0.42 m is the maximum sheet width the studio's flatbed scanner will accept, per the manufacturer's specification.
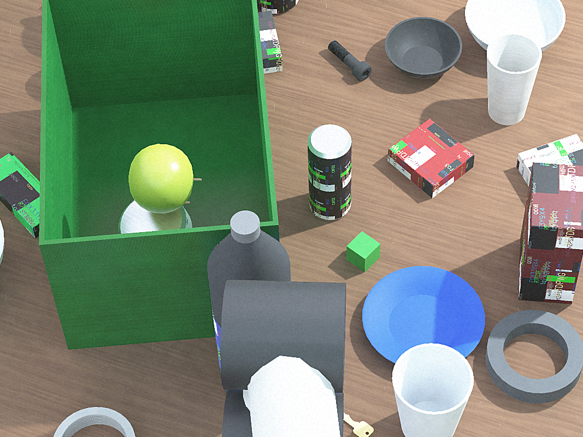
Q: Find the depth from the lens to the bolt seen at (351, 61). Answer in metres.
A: Roughly 2.08 m.
